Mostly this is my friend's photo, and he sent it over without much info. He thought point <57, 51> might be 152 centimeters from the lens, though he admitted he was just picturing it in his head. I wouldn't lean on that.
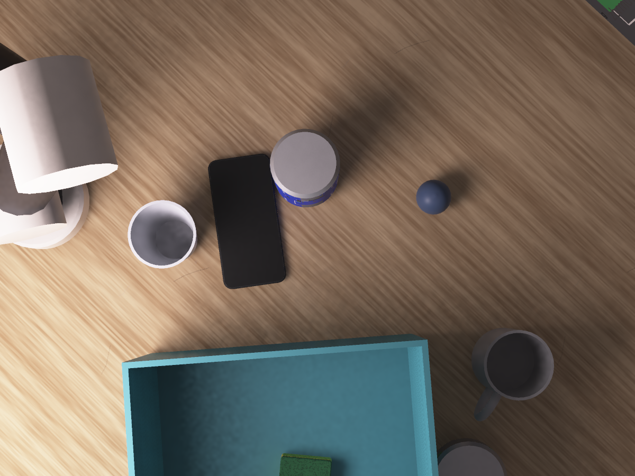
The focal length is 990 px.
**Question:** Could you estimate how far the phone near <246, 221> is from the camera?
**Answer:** 113.9 centimeters

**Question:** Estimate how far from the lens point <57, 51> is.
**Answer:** 116 centimeters

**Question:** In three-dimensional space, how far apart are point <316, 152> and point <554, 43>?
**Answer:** 33.2 centimeters

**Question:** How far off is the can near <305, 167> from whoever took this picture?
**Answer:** 104 centimeters

